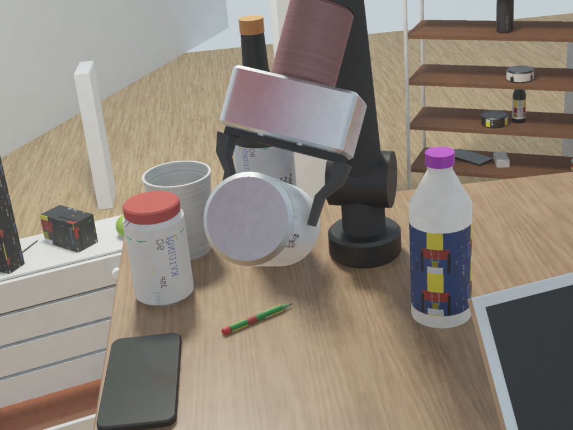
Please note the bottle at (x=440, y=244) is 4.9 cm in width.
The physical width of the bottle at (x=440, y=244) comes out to 4.9 cm.
